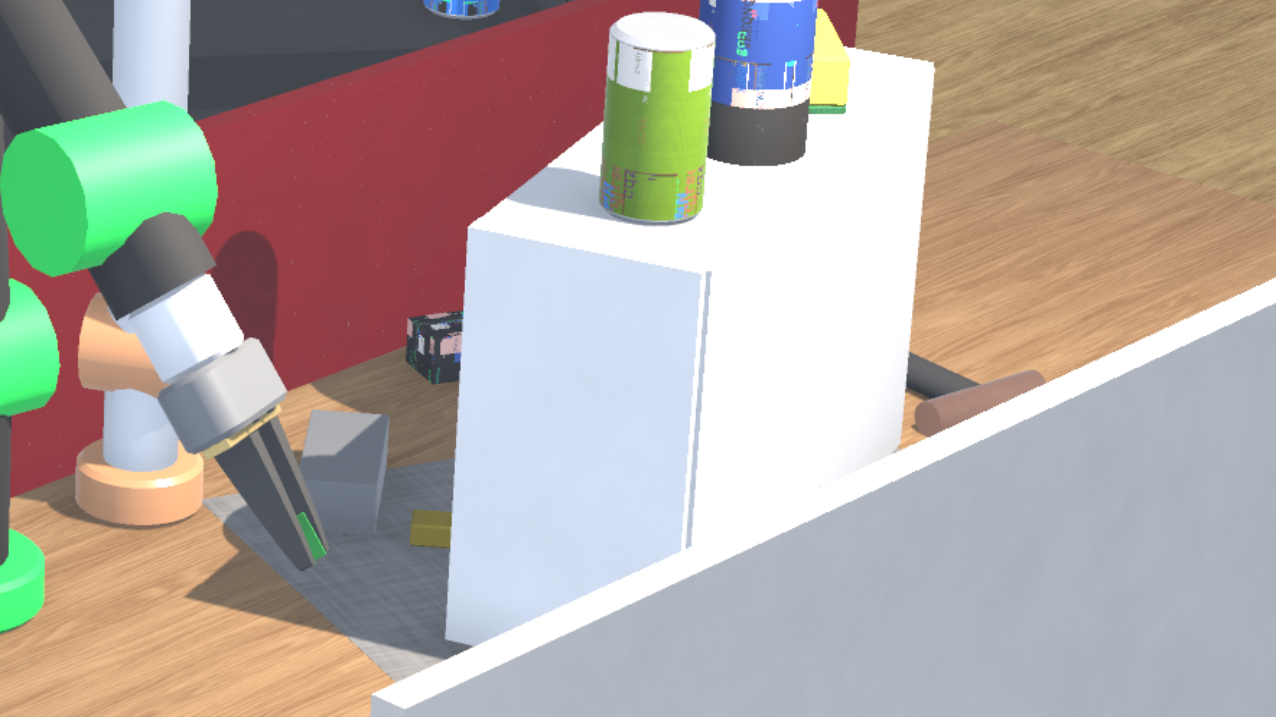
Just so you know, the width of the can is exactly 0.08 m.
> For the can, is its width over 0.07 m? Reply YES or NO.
YES.
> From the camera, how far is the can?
3.62 m.
